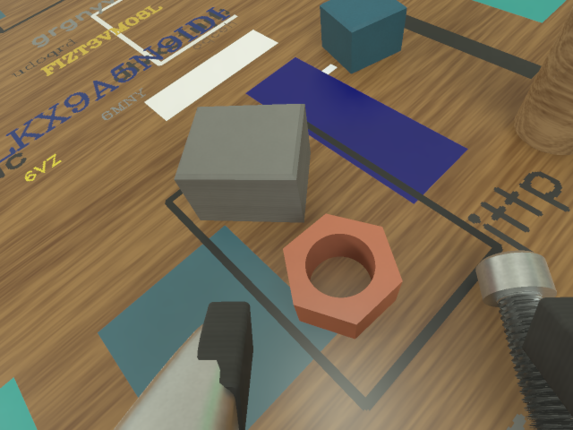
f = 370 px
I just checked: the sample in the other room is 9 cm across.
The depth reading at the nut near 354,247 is 12 cm.
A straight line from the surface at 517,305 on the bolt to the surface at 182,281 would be 11 cm long.
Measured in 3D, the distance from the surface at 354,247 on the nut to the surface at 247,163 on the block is 4 cm.
